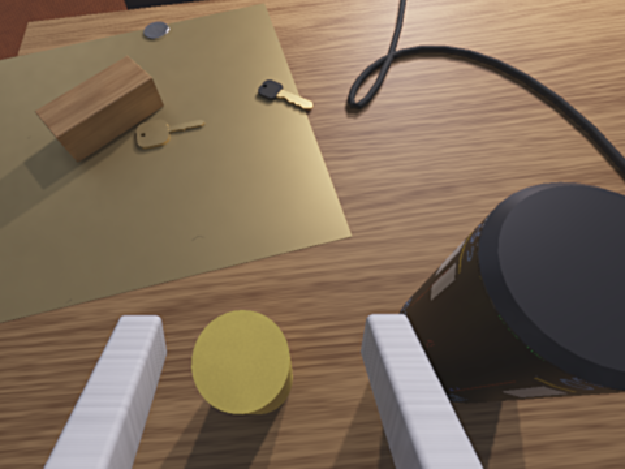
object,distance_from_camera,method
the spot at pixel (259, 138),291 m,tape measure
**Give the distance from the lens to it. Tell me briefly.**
I think there's been a mix-up: it looks like 291 mm, not 291 m.

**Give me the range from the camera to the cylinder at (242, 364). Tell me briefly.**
The depth is 145 mm.

